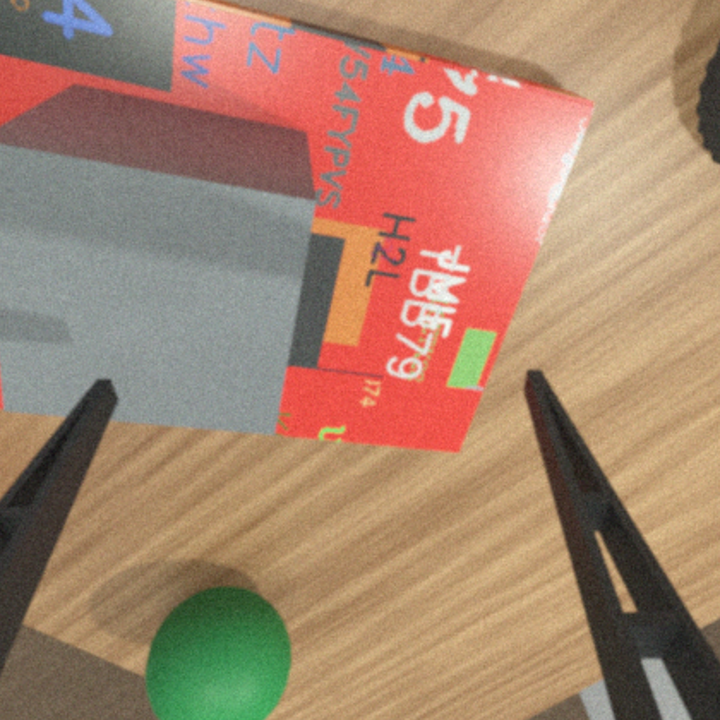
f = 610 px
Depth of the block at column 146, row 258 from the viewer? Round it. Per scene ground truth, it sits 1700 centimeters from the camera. About 11 centimeters, going by the photo. Is 1700 centimeters a typo?
